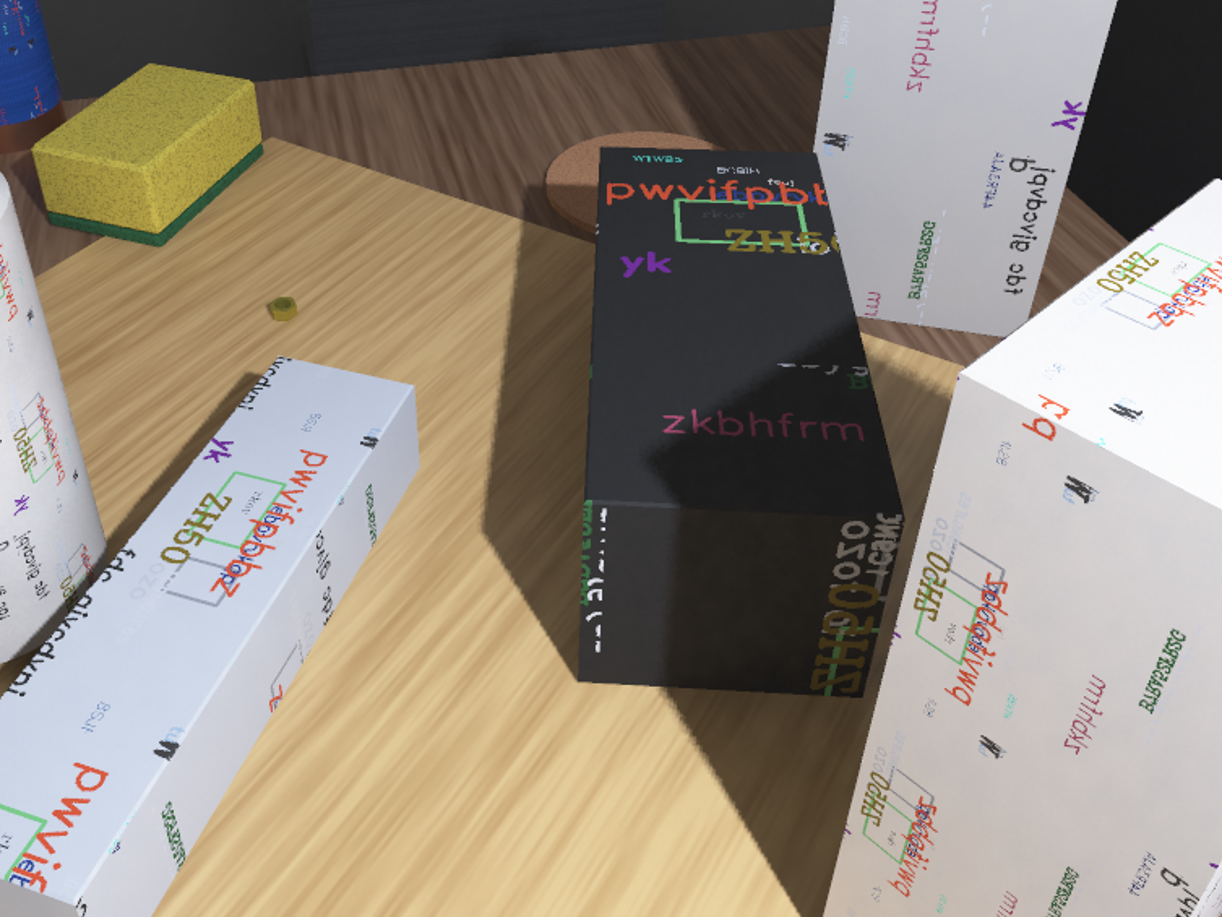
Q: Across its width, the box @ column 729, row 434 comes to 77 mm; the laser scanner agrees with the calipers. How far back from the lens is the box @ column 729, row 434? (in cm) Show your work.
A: Physical size = 7.7 cm (as stated)
Edge pixels: (587, 414), (881, 427)
Size in the image = √((881 − 587)² + (427 − 414)²) = 294 px
Focal length ≈ 1270 px
Depth = focal length × physical size / size in the image = 1270 × 7.7 / 294 = 33.3 cm
